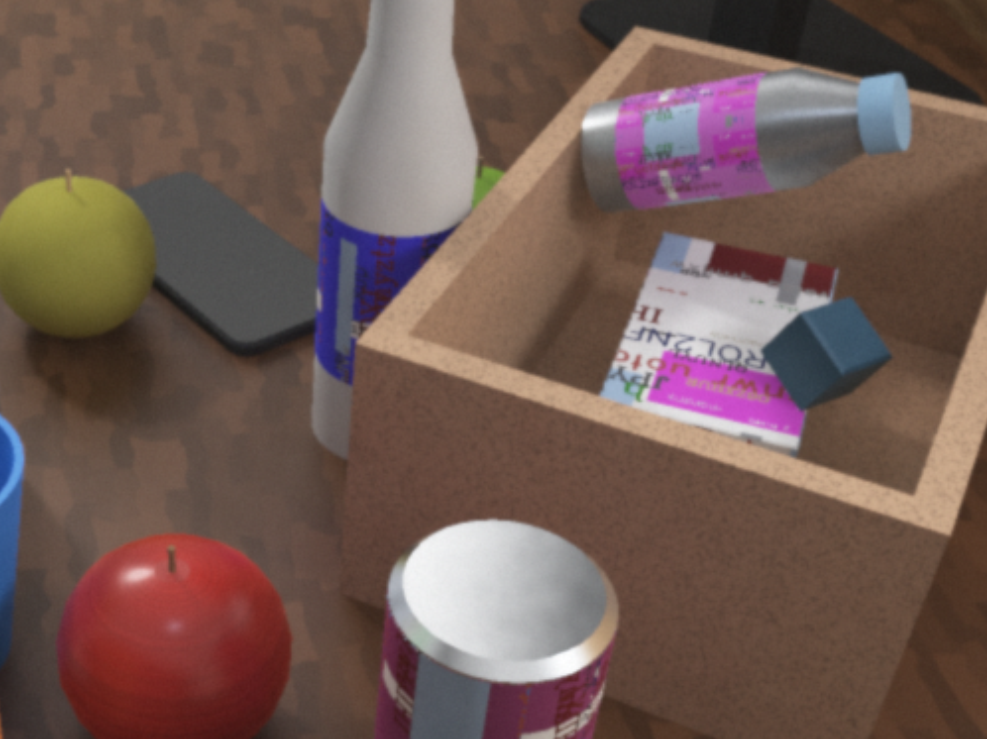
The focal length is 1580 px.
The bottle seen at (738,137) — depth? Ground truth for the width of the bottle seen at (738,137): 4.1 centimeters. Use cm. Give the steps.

Physical span = 4.1 cm (your figure)
Endpoints: (738, 78), (754, 193)
Apparent span = sqrt((754 - 738)^2 + (193 - 78)^2) = 116 px
Distance = focal length * physical span / apparent span = 1580 * 4.1 / 116 = 55.8 cm
